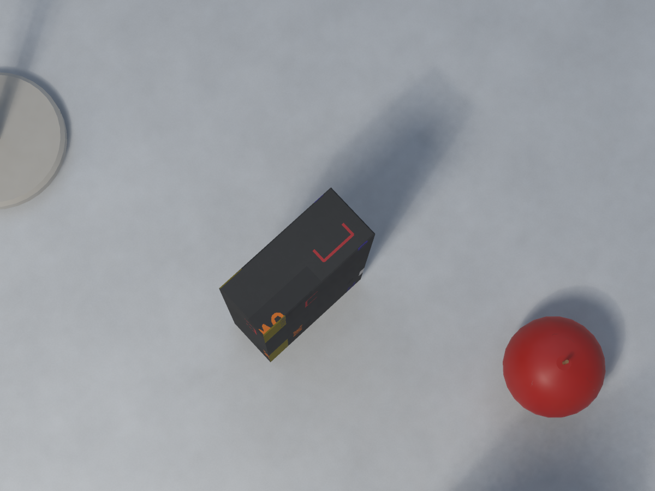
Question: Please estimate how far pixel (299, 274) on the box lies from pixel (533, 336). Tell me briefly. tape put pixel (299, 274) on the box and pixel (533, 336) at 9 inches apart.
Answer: Going straight from pixel (299, 274) on the box to pixel (533, 336) covers 9 inches.

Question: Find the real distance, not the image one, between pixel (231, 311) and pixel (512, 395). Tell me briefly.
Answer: The straight-line distance between pixel (231, 311) and pixel (512, 395) is 9 inches.

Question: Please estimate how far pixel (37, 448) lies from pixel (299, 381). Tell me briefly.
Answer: Measured in 3D, the distance from pixel (37, 448) to pixel (299, 381) is 9 inches.

